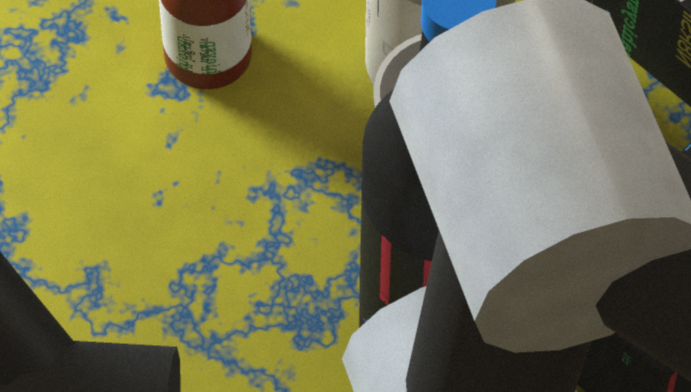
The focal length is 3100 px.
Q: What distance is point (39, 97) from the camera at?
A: Relative to the camera, point (39, 97) sits at a depth of 158.1cm.
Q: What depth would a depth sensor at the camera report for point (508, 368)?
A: Relative to the camera, point (508, 368) sits at a depth of 115.6cm.
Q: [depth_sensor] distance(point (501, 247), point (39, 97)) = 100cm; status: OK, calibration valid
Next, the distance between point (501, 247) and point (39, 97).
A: A string stretched from point (501, 247) to point (39, 97) would measure 100cm.
